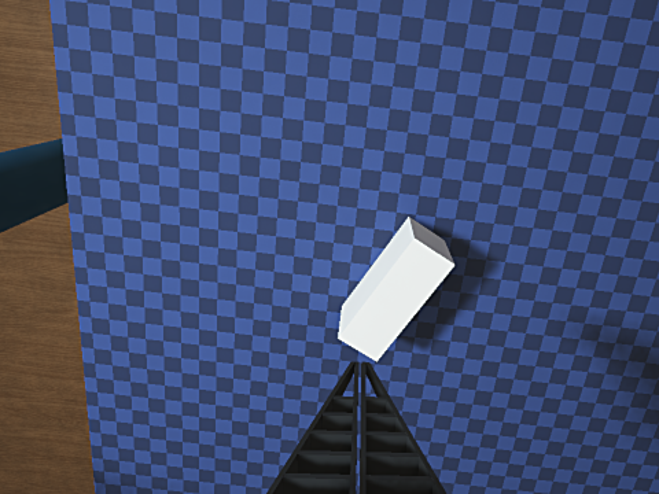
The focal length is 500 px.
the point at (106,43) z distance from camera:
29.2 centimetres.
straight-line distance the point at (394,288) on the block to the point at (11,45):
132.2 centimetres.
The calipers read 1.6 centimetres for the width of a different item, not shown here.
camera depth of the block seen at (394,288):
28.4 centimetres.
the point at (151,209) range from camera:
32.5 centimetres.
